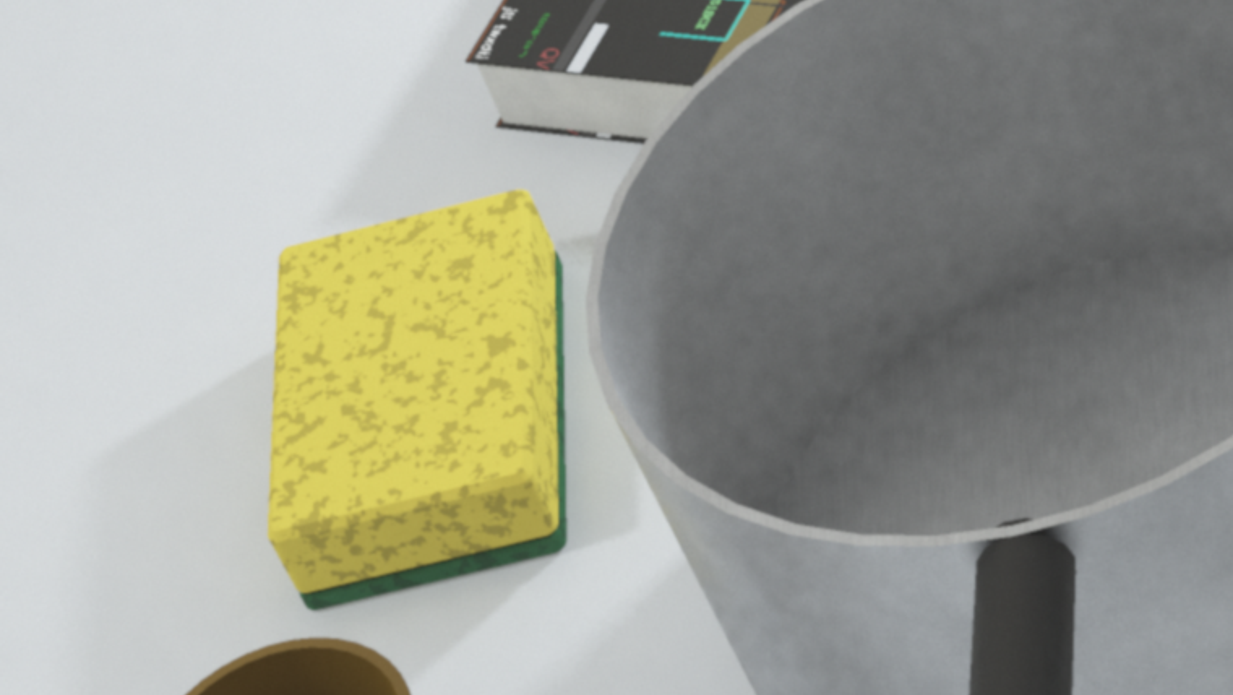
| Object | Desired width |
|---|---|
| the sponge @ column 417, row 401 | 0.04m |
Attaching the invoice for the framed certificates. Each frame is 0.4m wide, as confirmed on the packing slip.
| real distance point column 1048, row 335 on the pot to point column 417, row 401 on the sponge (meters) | 0.16 |
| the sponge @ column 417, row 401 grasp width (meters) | 0.07 |
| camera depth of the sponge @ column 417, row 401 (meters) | 1.32 |
